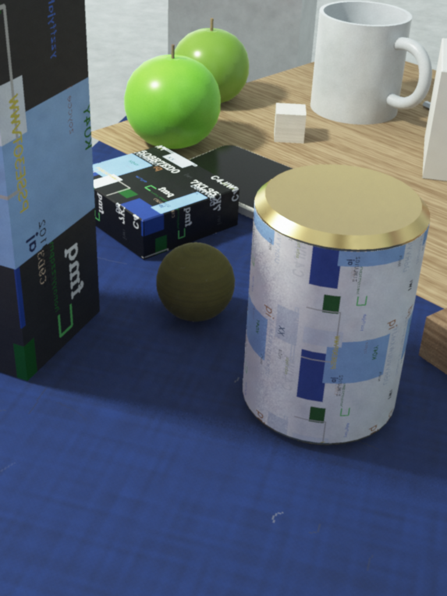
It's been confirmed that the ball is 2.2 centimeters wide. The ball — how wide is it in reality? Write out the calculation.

Actual size = 2.2 cm (as stated)
Answer: 2.2 cm
